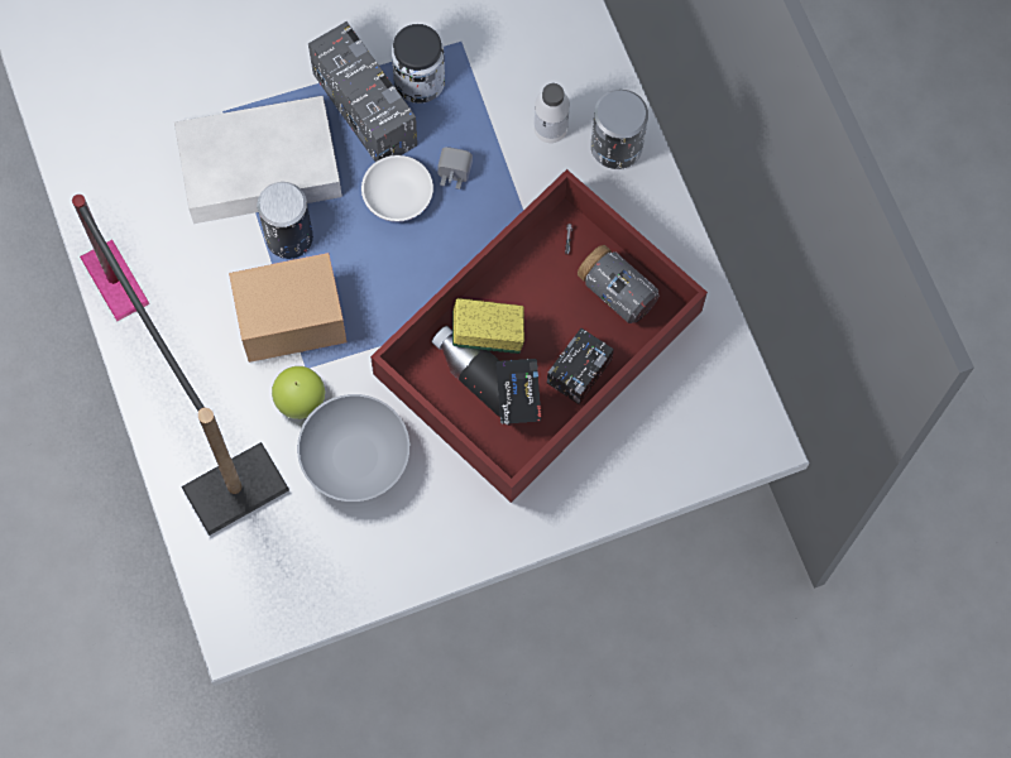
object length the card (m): 0.08
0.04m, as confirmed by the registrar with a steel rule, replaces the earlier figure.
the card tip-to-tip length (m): 0.04
